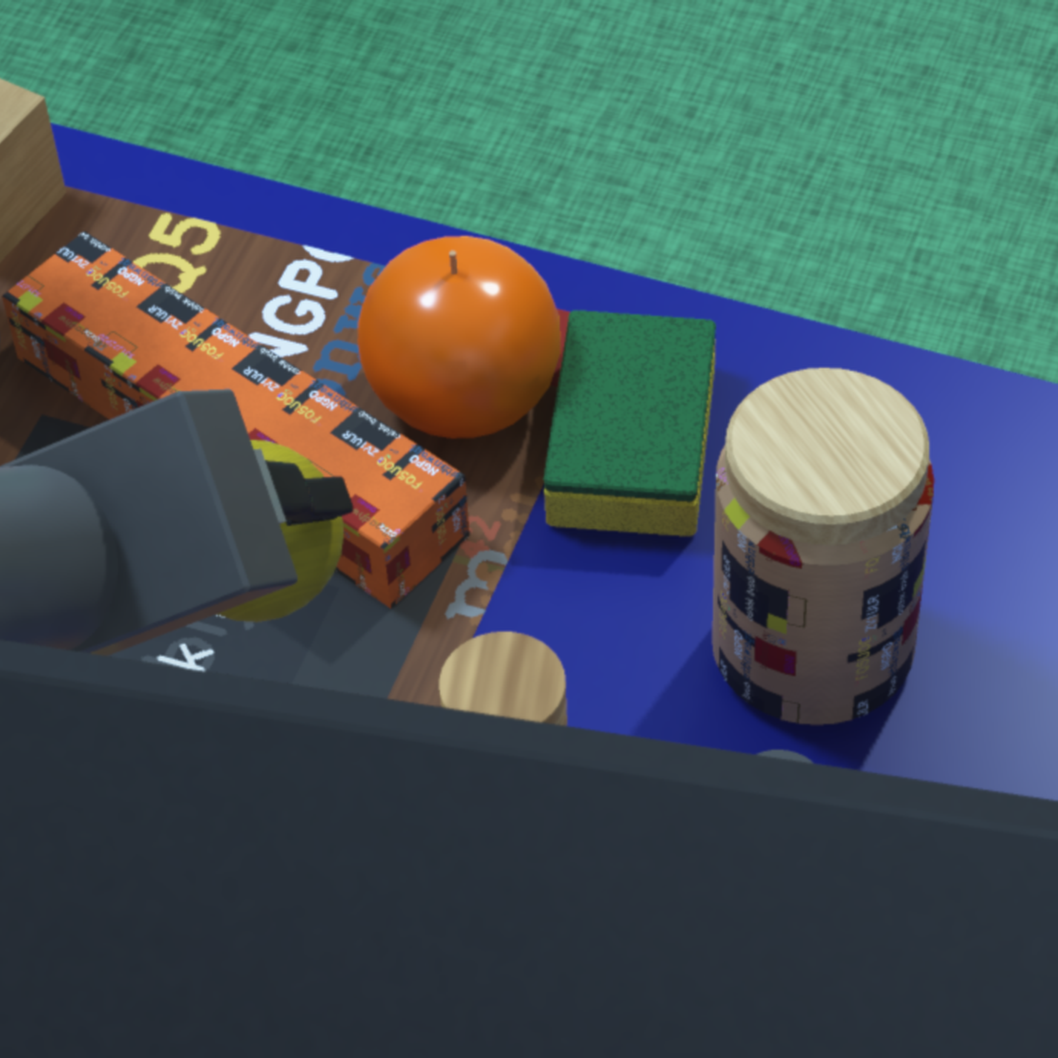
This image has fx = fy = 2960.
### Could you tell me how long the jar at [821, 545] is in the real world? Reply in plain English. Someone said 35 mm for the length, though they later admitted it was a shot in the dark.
The overall length of the jar at [821, 545] works out to 130 mm.

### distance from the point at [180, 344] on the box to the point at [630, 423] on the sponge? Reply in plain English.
A straight line from the point at [180, 344] on the box to the point at [630, 423] on the sponge would be 174 mm long.

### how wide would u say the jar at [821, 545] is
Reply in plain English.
The width across the jar at [821, 545] works out to 72 mm.

